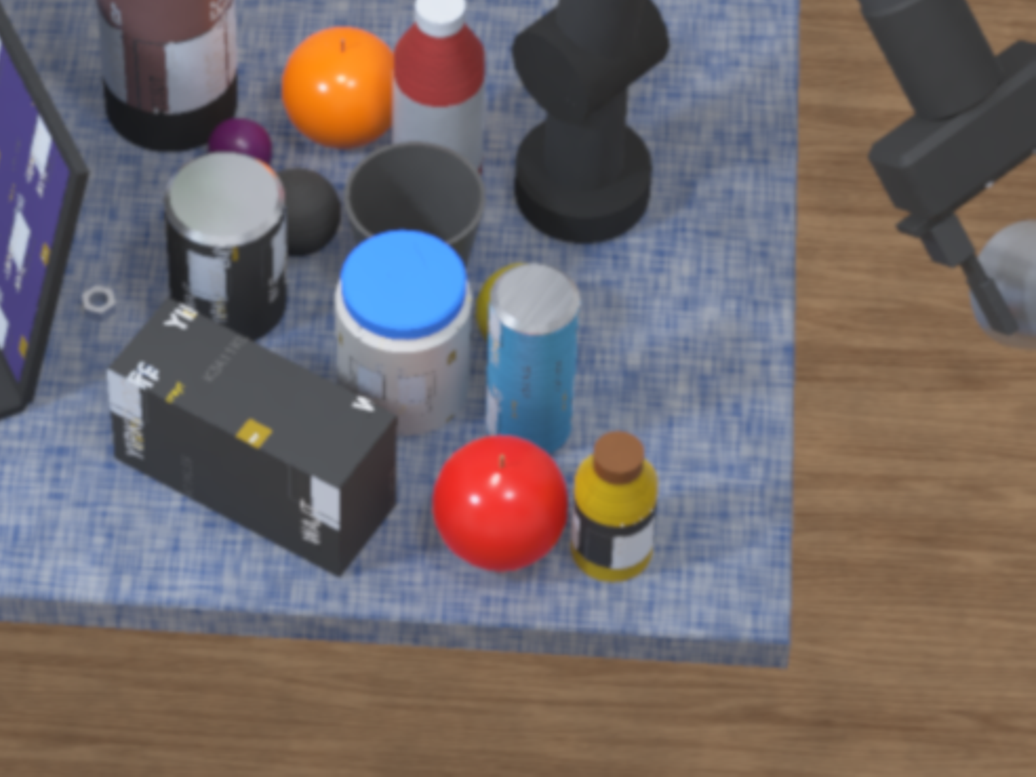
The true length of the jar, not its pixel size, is 0.13 metres.
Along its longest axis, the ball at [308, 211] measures 0.05 metres.
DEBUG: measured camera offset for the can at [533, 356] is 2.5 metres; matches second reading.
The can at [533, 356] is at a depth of 2.5 metres.
